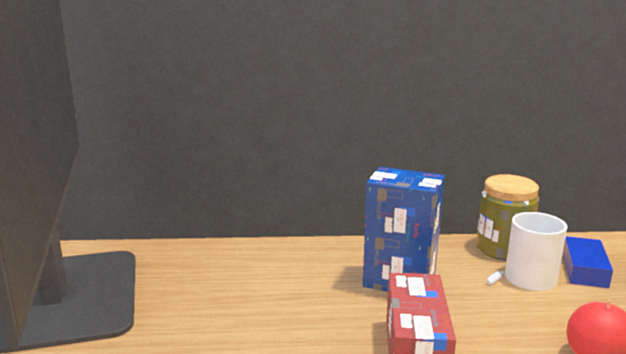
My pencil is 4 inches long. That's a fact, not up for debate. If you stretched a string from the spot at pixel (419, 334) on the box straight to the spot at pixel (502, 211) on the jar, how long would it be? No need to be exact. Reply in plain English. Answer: Straight line: 13 inches.
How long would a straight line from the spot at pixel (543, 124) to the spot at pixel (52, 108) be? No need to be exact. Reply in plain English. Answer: Straight line: 36 inches.
